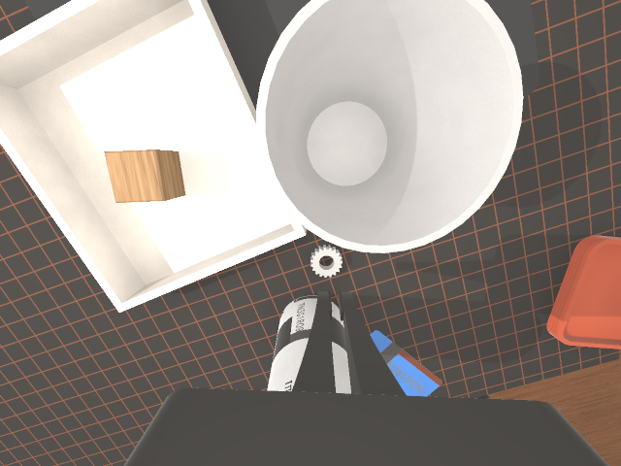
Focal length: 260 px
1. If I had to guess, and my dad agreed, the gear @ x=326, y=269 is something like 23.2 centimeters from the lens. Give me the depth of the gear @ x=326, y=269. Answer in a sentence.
The camera is 20.4 centimeters from the gear @ x=326, y=269.
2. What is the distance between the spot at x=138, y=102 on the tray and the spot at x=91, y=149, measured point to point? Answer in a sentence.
That's roughly 4.8 centimeters.
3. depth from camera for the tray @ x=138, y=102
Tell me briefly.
17.5 centimeters.
